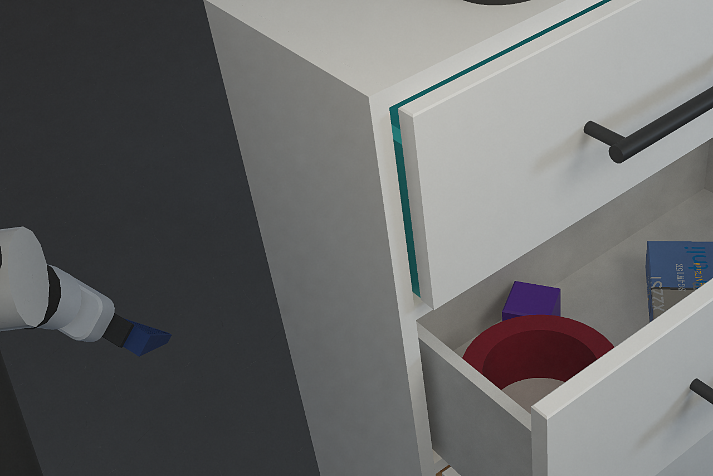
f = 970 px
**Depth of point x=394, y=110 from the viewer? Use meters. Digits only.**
0.7

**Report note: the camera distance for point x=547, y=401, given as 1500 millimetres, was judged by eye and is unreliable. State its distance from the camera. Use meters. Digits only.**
0.507

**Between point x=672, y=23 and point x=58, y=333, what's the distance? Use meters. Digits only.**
0.934

